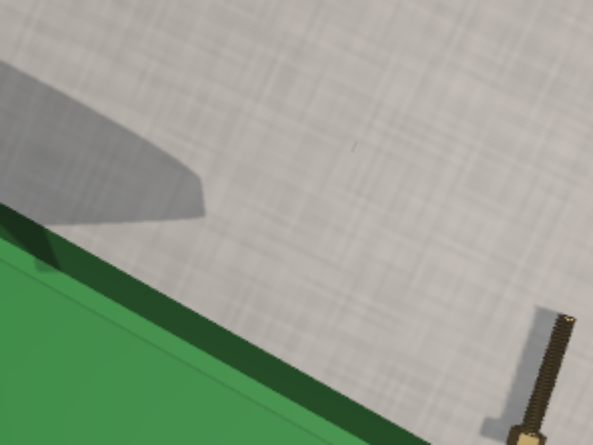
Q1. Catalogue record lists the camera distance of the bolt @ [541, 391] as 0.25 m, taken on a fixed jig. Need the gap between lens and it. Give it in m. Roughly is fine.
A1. 0.25

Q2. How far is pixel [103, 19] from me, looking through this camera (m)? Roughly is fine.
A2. 0.27

